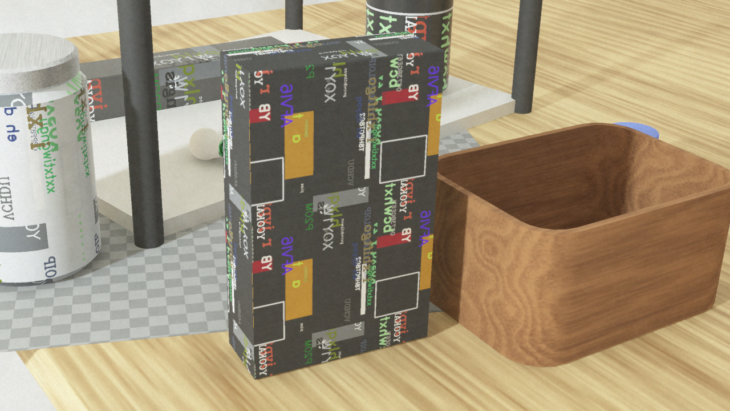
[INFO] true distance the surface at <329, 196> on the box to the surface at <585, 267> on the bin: 6 inches
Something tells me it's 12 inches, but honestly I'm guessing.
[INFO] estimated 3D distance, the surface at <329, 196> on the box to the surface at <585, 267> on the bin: 6 inches
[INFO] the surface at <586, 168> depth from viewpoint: 27 inches
